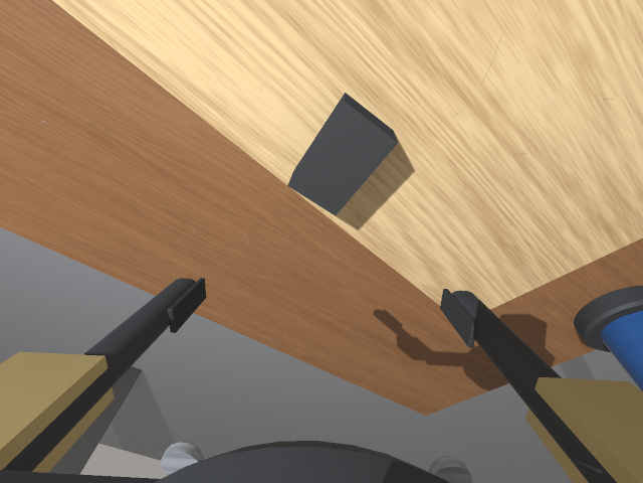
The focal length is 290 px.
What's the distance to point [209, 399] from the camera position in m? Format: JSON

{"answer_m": 2.253}

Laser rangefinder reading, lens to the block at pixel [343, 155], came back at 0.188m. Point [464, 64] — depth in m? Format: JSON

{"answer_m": 0.174}

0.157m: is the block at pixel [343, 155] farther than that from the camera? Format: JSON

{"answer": true}

